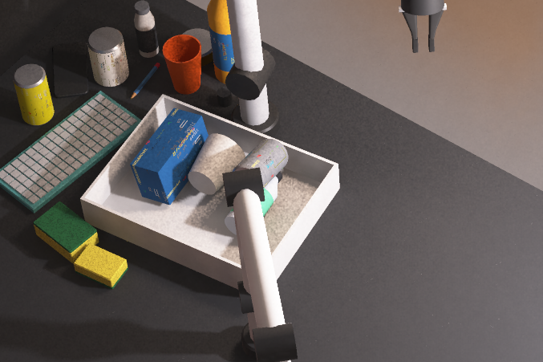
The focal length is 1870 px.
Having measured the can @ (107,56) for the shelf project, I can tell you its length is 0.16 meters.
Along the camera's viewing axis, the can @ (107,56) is 4.82 meters out.
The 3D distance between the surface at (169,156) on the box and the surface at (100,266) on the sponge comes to 0.32 meters.
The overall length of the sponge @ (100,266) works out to 0.12 meters.
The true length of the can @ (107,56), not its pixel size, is 0.16 meters.
